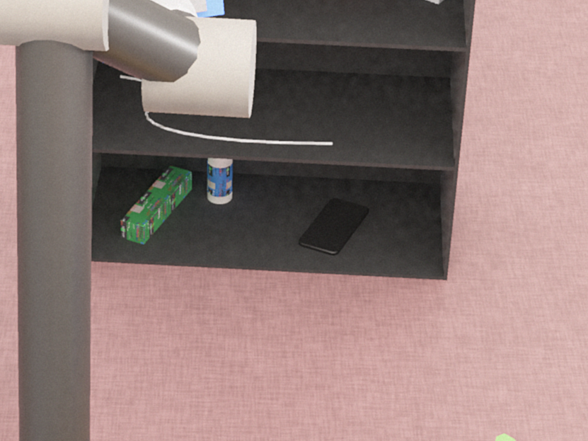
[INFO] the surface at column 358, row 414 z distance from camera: 10.1 ft
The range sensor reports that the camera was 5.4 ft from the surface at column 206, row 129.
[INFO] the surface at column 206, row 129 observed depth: 5.4 ft
